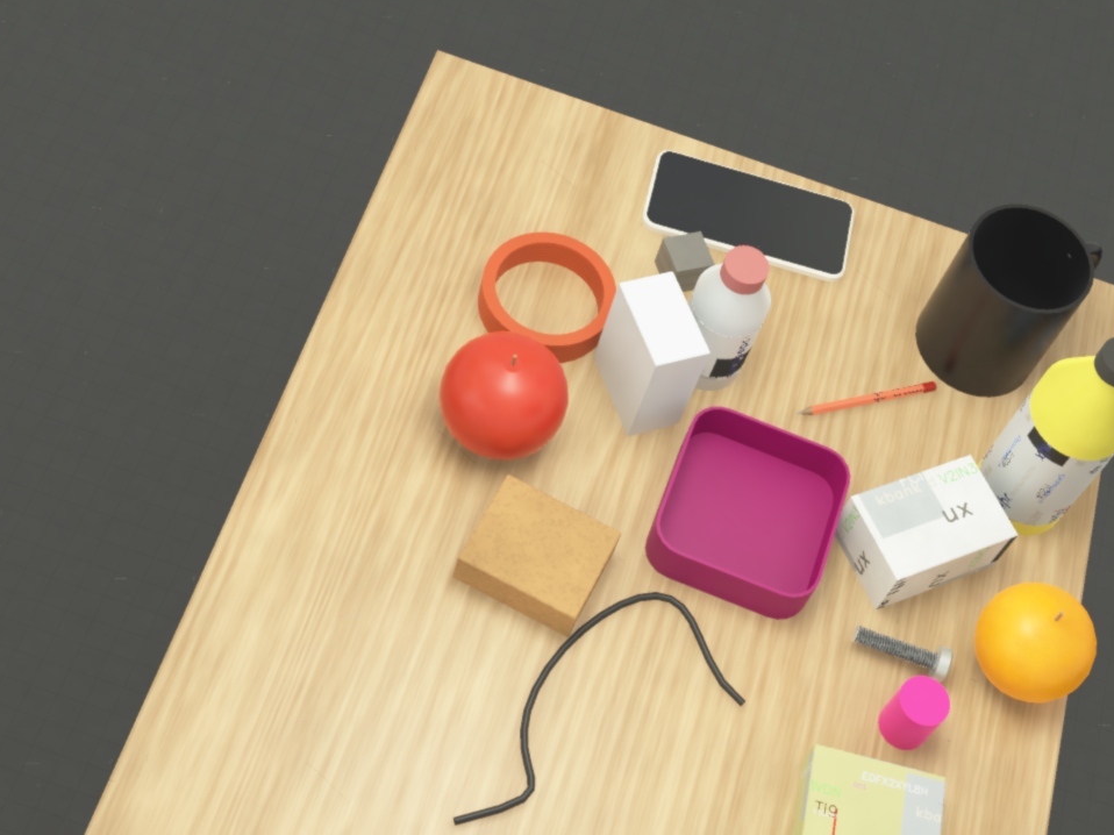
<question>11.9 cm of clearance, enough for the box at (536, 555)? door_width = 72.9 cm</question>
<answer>yes</answer>
